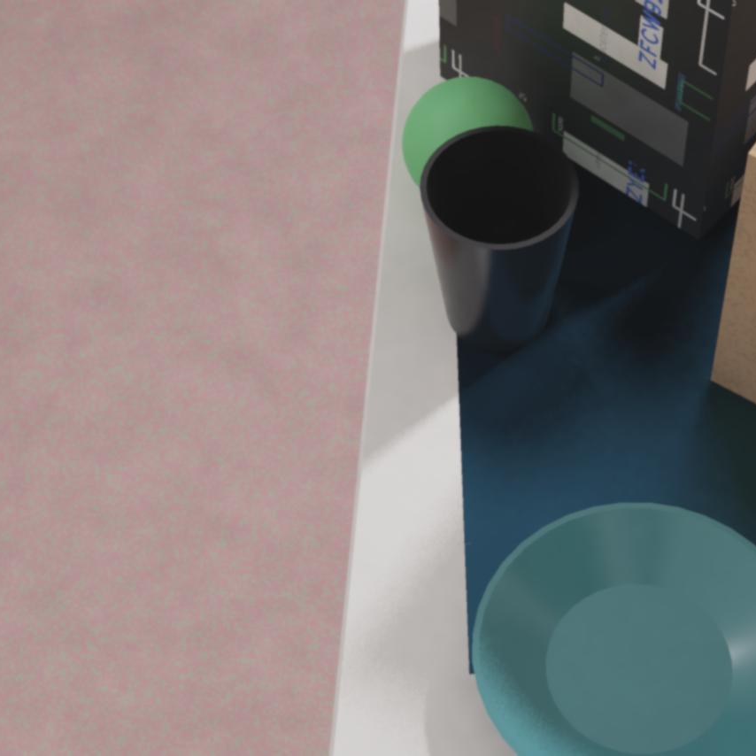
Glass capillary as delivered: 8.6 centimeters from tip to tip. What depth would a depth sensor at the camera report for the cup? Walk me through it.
True size ≈ 6.6 cm
Edges: (426, 219), (563, 253)
Size in pixels = √((563 − 426)² + (253 − 219)²) = 141 px
Focal length ≈ 2120 px
Distance from the camera = focal length × true size ÷ size in pixels = 2120 × 6.6 ÷ 141 = 99.2 cm
